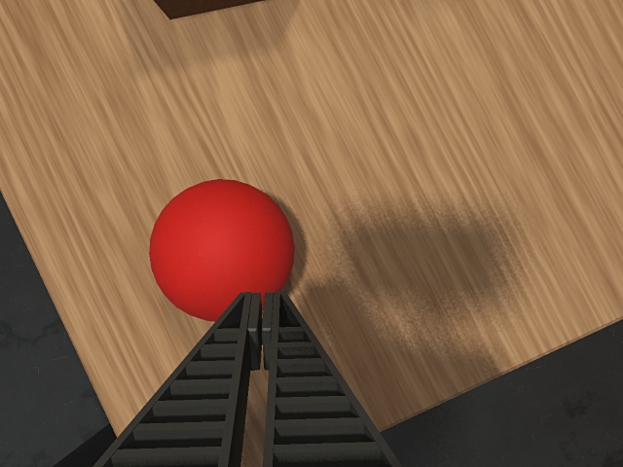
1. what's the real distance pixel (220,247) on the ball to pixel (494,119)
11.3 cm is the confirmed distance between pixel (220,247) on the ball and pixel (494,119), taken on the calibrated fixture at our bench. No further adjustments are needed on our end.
11.3 cm
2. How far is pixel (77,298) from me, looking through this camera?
20.3 cm
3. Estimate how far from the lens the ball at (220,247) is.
14.9 cm
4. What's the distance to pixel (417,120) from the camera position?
19.2 cm
